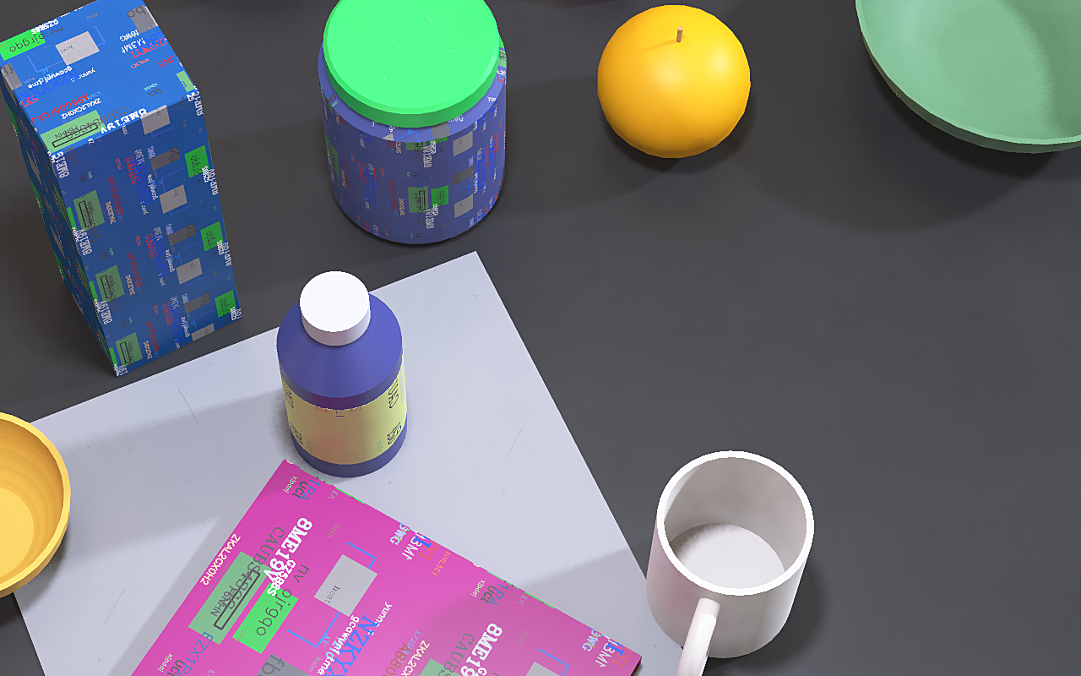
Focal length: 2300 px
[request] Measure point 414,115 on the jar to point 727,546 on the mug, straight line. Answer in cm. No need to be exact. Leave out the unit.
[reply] 25
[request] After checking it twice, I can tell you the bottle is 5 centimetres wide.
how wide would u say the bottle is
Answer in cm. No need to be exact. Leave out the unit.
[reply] 5
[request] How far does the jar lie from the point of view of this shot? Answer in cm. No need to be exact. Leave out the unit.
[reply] 97
